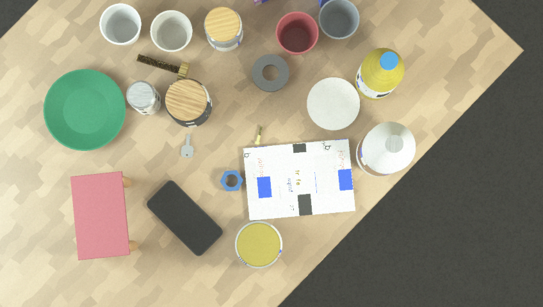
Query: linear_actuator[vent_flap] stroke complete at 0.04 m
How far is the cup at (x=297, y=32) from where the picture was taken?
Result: 2.39 m.
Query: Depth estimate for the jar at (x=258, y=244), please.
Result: 2.26 m.
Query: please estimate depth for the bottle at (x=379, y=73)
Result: 2.15 m.
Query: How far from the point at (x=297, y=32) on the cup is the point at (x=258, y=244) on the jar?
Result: 0.43 m.
